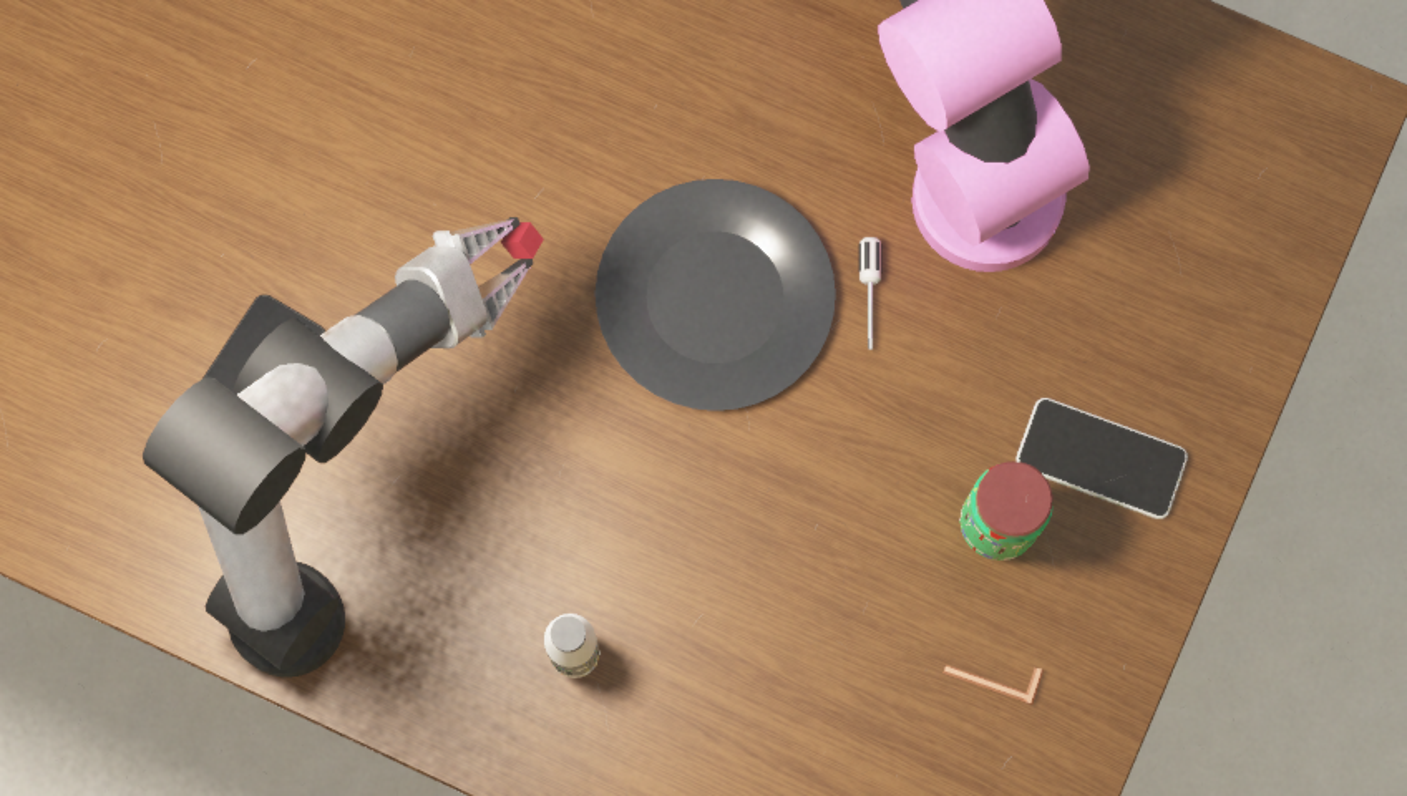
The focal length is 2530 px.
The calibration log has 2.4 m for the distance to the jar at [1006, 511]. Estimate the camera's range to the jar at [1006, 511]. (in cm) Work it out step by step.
Depth = 240.0 cm (your figure)
There's nothing to calculate: the depth is 240.0 cm.
